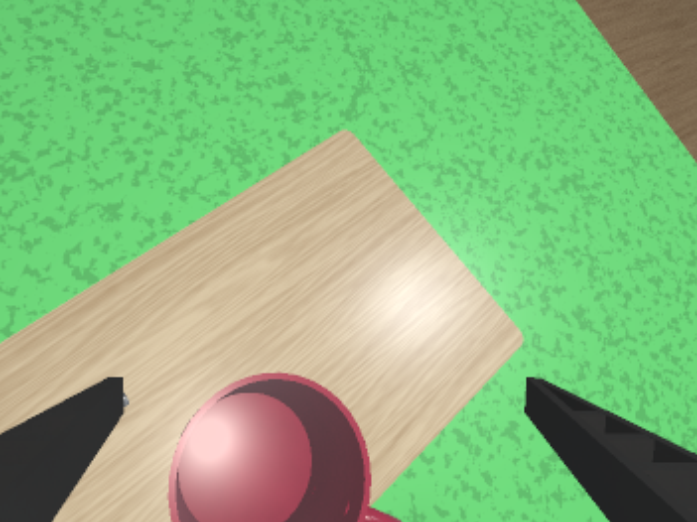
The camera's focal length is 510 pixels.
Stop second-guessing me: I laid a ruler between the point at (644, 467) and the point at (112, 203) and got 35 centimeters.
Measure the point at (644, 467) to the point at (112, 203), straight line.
35 centimeters.

